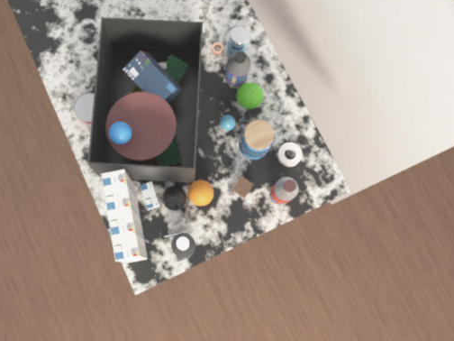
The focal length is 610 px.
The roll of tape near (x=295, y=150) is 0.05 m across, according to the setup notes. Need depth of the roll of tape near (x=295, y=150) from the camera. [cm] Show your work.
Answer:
Real size = 5.0 cm (as stated)
Edges: (281, 162), (298, 146)
Size in the image = sqrt((298 - 281)^2 + (162 - 146)^2) = 23 px
Distance = focal length * real size / size in the image = 610 * 5.0 / 23 = 132.6 cm
